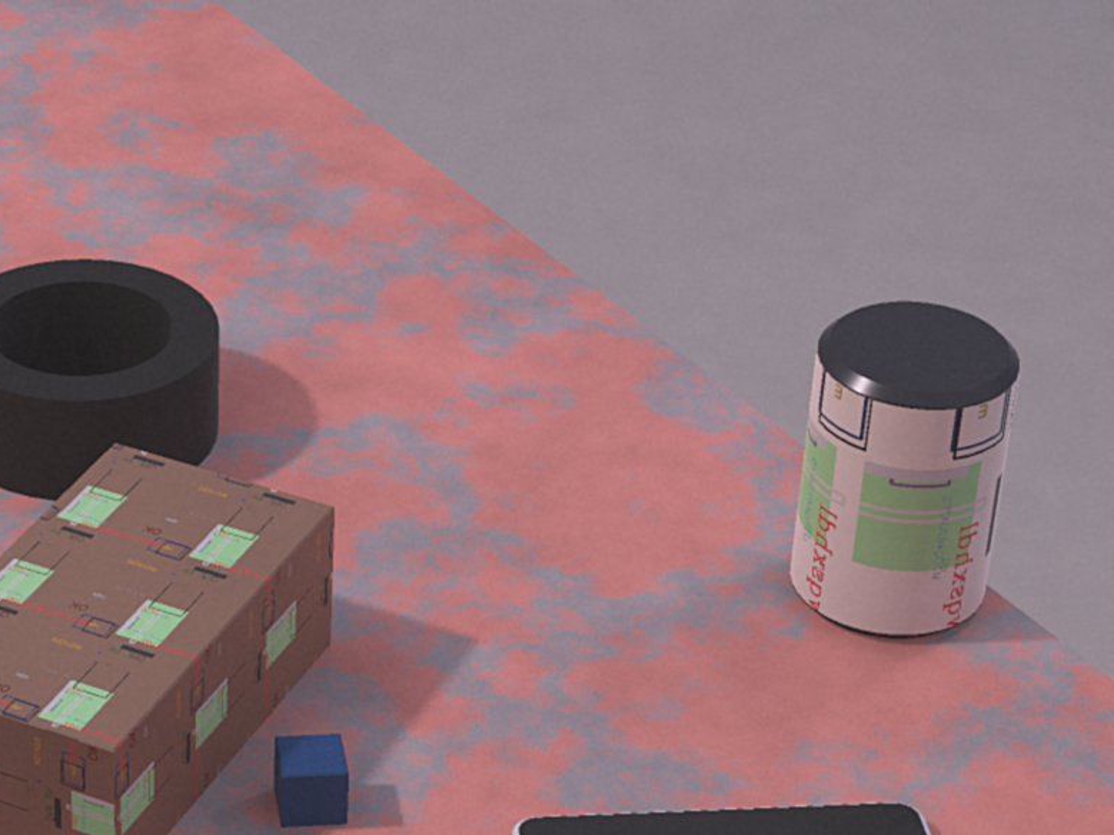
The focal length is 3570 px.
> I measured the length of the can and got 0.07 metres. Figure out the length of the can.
0.07 metres
